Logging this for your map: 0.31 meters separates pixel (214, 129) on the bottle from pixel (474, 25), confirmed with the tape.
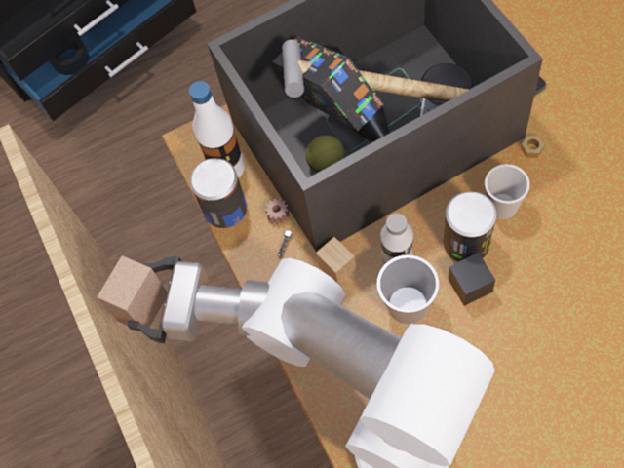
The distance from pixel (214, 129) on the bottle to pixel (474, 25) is 0.31 meters.
